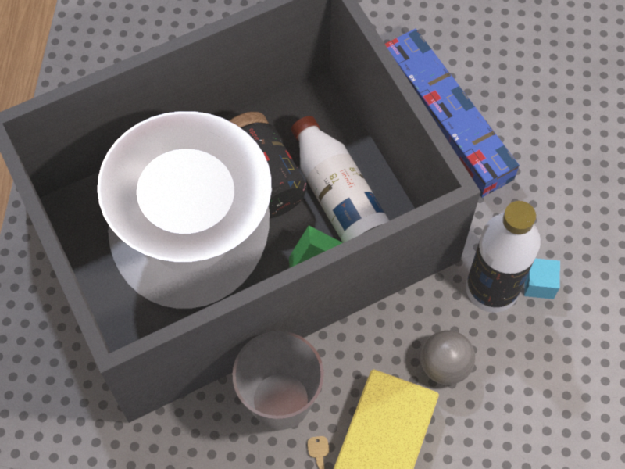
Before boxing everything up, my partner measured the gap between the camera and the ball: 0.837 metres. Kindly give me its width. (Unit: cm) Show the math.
Distance from the camera = 83.7 cm (given)
Edge pixels: (420, 357), (474, 357)
Span in pixels = 474 − 420 = 54 px
Focal length ≈ 1120 px
Actual span = distance from the camera × span in pixels / focal length = 83.7 × 54 / 1120 = 4.0 cm
